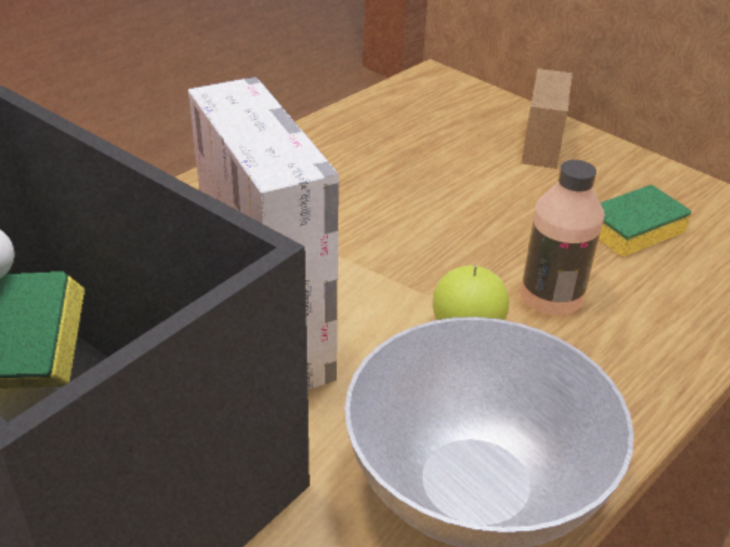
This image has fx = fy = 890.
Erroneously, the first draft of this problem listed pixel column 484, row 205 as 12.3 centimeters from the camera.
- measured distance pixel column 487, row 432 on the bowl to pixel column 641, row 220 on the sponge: 32.1 centimeters
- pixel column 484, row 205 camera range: 94.8 centimeters
